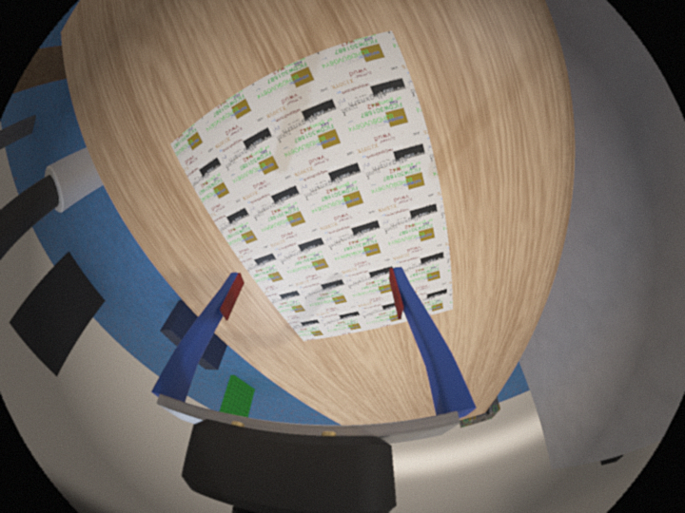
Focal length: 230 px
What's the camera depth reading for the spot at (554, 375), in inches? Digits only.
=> 18.1
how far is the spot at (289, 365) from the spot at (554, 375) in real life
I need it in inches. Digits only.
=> 33.1
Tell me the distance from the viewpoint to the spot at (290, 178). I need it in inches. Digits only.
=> 7
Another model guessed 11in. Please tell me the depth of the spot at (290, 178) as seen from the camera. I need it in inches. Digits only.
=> 7
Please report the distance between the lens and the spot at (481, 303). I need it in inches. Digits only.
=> 10.1
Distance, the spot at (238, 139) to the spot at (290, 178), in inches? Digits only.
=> 2.2
